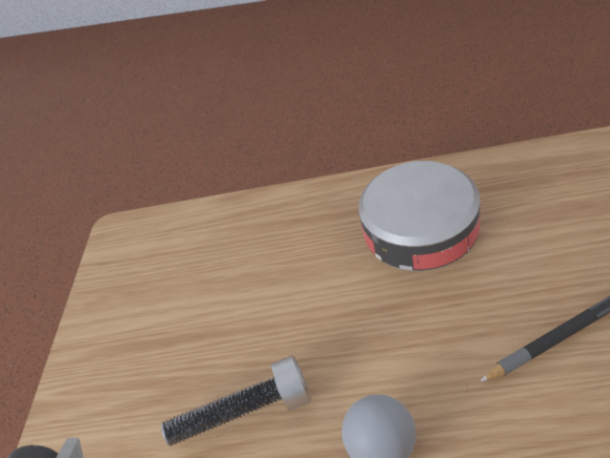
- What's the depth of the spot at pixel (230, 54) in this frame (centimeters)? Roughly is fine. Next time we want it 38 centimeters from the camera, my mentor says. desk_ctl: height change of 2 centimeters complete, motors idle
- About 69 centimeters.
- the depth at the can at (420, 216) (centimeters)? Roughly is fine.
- About 39 centimeters.
